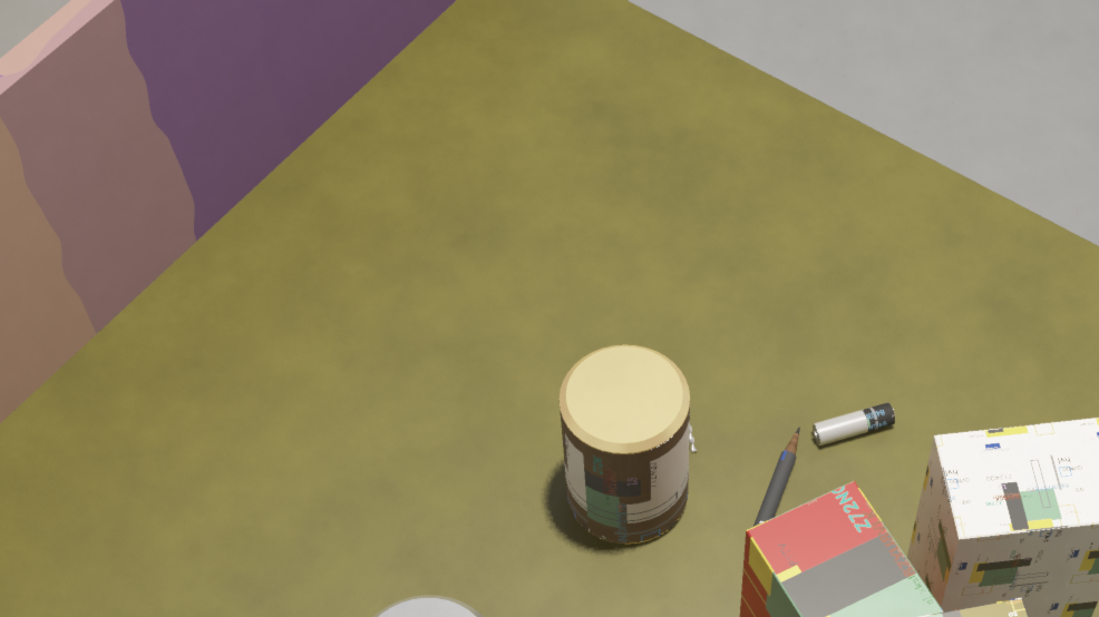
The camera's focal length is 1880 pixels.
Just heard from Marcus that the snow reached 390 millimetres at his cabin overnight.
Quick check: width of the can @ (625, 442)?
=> About 71 millimetres
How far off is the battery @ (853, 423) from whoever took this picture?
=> About 1162 millimetres
